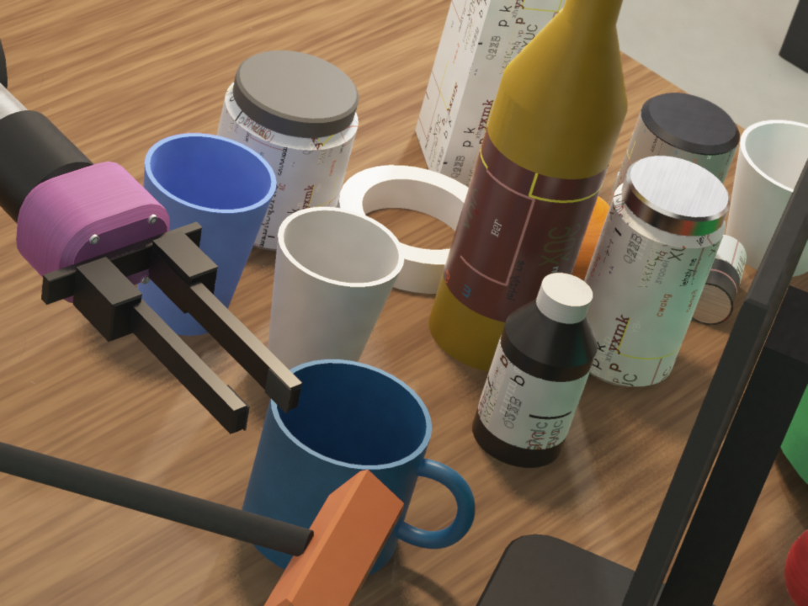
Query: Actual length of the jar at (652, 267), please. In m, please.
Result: My estimate is 0.15 metres.
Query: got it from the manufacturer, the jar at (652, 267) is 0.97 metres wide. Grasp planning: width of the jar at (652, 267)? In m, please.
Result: That 0.97 metres doesn't fit this picture. I'd estimate 0.07 metres.
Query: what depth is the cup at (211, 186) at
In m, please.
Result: 1.47 metres or so.
